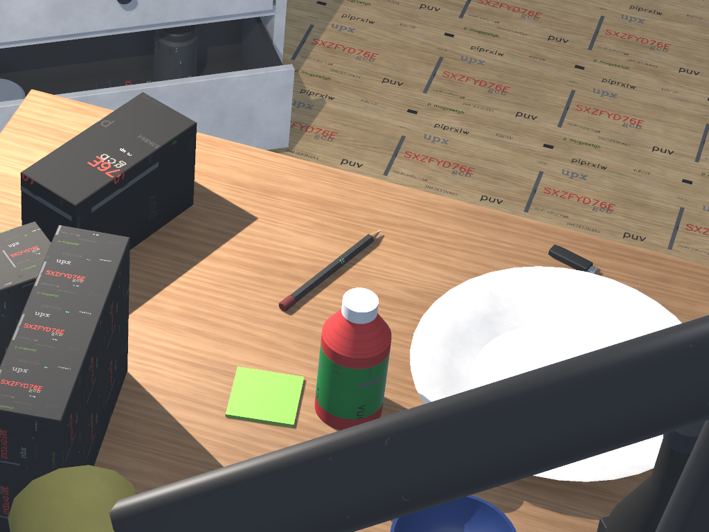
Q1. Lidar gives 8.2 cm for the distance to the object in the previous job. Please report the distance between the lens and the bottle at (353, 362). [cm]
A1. 184.9 cm

